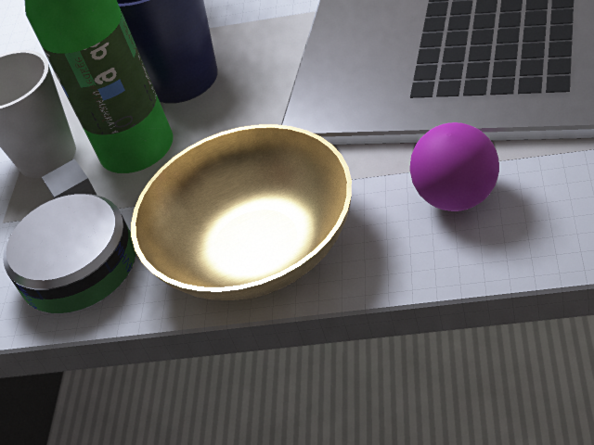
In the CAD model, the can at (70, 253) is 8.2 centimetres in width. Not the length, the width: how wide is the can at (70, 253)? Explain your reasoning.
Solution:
True size = 8.2 cm (given)
So the width is 8.2 cm.
